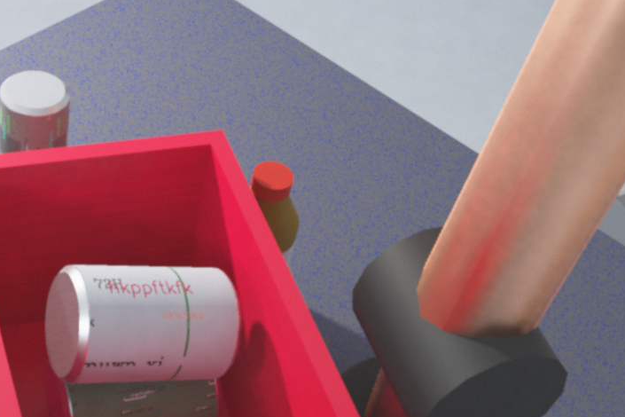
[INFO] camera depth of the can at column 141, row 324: 28 inches.
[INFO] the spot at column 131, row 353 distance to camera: 28 inches.
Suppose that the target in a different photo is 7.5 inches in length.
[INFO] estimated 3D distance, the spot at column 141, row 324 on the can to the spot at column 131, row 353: 0.8 inches.
